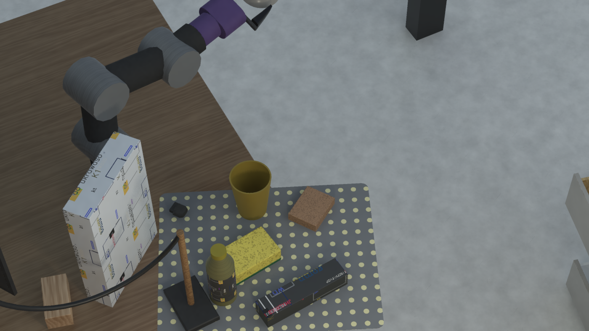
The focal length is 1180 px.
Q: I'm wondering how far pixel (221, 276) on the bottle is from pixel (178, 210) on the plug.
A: 0.26 meters
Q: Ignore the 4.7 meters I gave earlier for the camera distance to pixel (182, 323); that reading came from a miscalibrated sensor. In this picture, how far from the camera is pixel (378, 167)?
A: 3.61 meters
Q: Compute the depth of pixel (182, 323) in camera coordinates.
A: 2.26 meters
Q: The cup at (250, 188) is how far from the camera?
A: 2.43 meters
